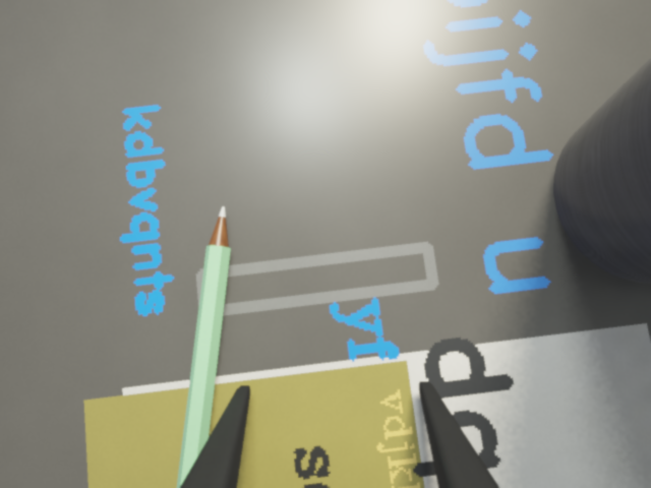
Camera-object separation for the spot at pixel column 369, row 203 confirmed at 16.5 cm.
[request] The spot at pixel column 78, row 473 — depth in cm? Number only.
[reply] 15.3
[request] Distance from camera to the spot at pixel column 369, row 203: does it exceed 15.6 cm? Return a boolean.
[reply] true
